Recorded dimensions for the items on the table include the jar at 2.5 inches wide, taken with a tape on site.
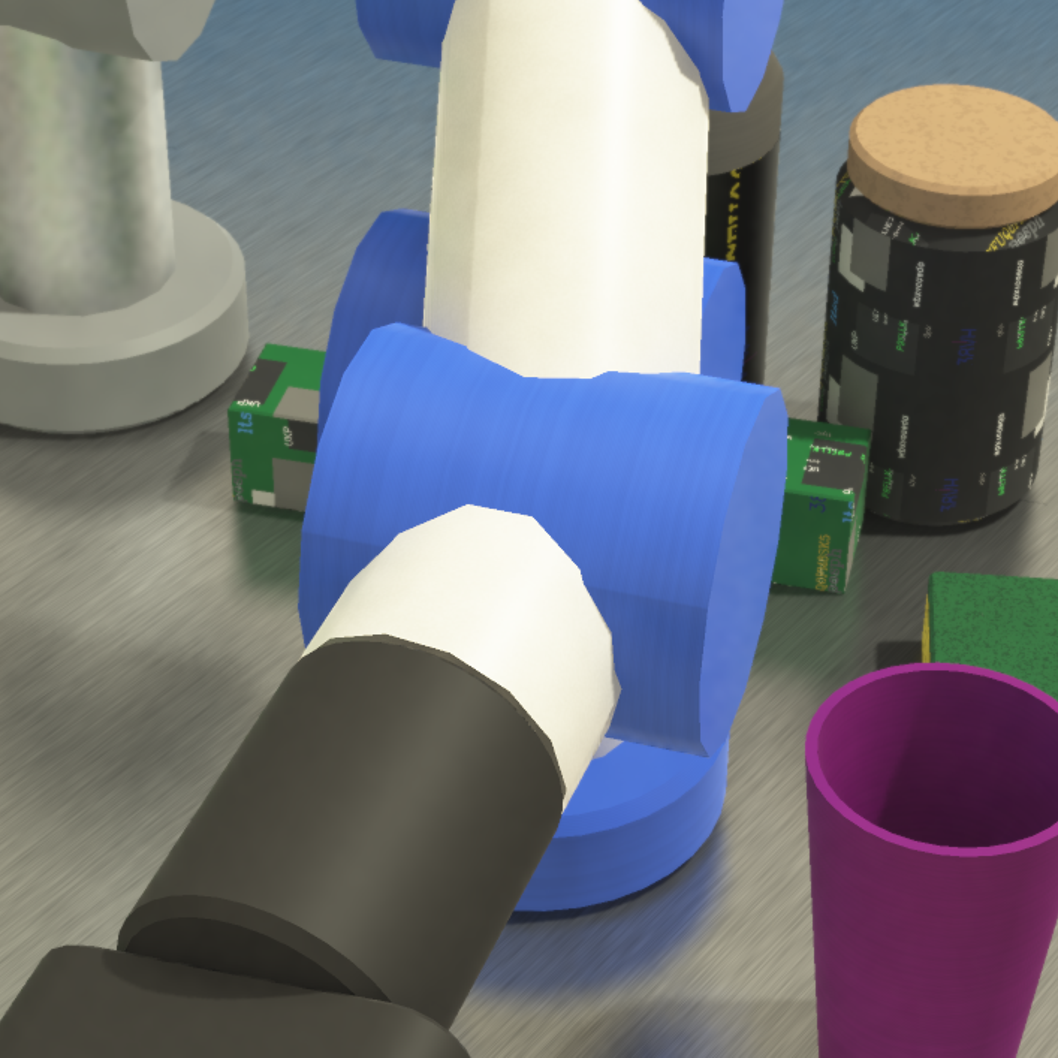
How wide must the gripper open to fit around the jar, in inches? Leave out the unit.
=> 2.5
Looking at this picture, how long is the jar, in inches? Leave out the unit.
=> 4.9
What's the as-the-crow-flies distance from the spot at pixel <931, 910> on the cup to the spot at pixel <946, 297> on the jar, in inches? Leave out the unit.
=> 9.3
